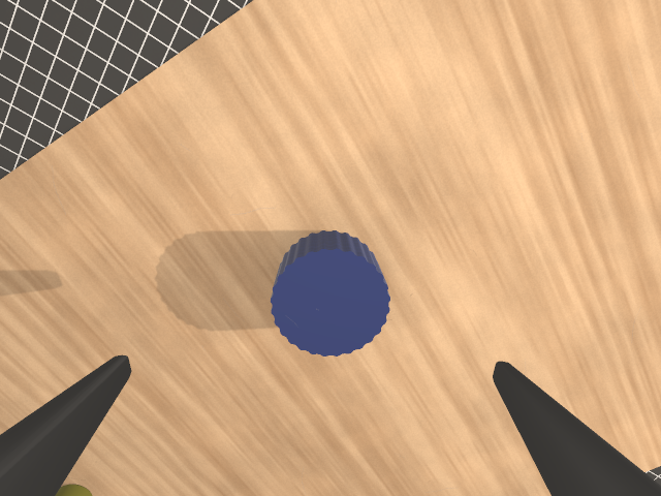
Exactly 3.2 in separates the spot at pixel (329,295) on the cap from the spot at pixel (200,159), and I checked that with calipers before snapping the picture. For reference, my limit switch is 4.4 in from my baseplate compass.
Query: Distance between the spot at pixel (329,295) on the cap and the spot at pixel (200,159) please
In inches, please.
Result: 3.2 in
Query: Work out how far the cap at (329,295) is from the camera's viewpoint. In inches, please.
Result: 5.8 in
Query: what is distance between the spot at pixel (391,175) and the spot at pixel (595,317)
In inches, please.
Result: 5.2 in
